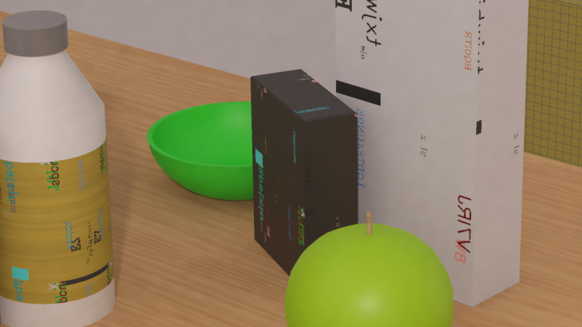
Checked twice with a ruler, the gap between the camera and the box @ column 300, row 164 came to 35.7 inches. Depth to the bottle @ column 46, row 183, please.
~34.2 inches
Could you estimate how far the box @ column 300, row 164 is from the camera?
35.7 inches
